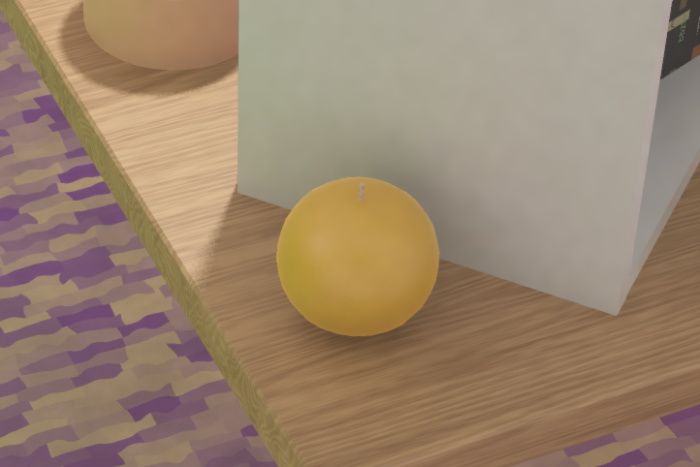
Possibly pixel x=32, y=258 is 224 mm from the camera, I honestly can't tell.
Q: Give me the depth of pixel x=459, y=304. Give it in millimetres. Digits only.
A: 1224
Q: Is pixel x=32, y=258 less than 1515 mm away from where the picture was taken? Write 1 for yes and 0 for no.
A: 0
